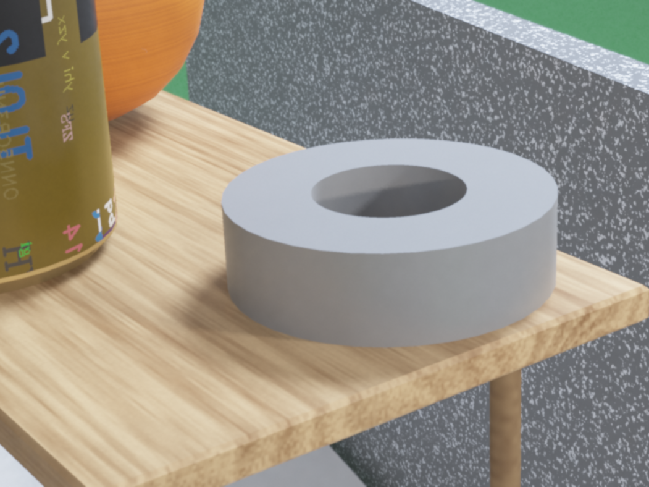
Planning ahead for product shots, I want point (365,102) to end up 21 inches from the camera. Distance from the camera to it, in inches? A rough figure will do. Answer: Roughly 25 inches from the viewpoint.
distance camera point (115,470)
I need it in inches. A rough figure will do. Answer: Maybe 9 inches.
